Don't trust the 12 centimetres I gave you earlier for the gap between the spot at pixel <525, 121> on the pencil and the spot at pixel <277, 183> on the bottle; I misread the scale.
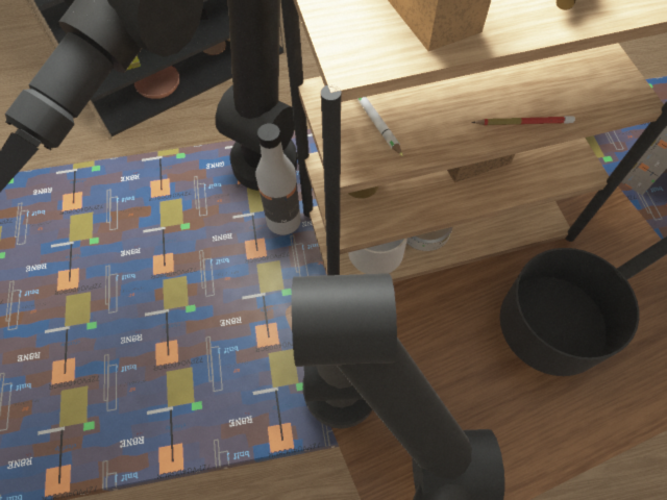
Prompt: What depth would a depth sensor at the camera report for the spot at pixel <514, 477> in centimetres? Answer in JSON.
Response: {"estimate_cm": 73.6}

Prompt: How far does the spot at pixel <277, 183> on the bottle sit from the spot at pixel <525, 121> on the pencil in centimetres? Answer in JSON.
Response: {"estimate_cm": 35.2}

